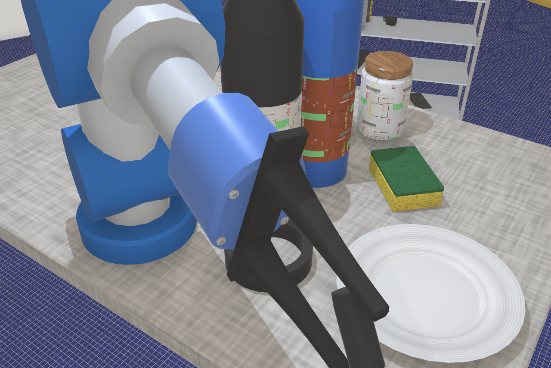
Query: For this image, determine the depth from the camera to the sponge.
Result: approximately 68.1cm
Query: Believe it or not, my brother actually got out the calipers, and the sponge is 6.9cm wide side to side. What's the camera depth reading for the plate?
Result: approximately 56.7cm
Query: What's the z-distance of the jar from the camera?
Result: approximately 75.7cm
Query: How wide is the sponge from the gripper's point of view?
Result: 6.9cm
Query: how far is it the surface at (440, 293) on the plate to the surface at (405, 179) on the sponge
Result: approximately 16.5cm
